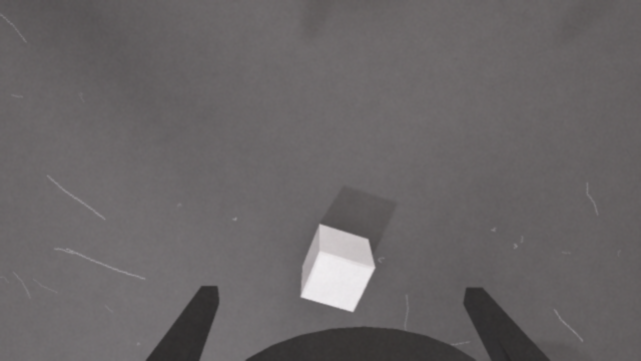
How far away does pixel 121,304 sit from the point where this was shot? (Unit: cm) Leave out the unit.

25.9

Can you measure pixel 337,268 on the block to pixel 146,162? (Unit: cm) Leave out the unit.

12.8

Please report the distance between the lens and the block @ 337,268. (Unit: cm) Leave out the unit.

20.9

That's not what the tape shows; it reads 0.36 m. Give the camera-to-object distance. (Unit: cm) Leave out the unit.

36

